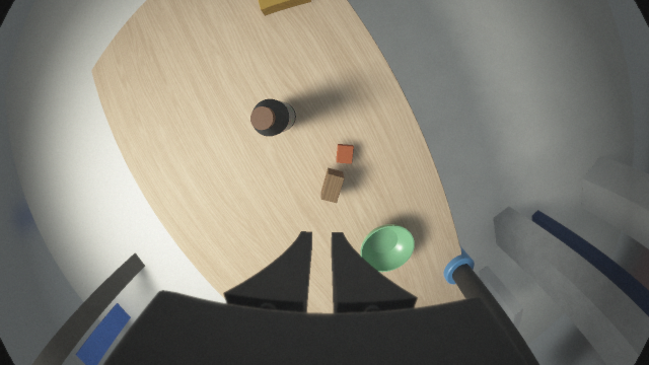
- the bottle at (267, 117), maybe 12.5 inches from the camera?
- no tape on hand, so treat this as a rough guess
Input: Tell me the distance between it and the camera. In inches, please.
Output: 10.4 inches
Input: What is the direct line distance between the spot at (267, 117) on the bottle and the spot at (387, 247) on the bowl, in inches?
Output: 14.6 inches
